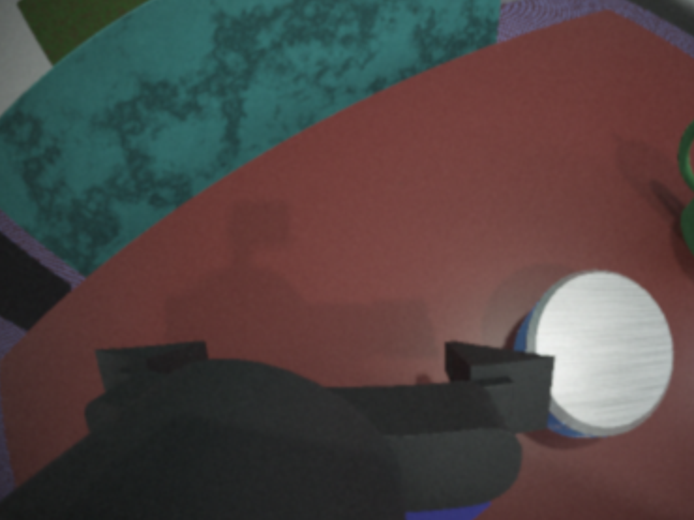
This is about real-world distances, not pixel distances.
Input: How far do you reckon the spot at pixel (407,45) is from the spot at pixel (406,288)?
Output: 0.54 metres
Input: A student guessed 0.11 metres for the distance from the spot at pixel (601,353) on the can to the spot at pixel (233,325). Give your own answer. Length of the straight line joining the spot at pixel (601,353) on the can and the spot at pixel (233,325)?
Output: 0.2 metres
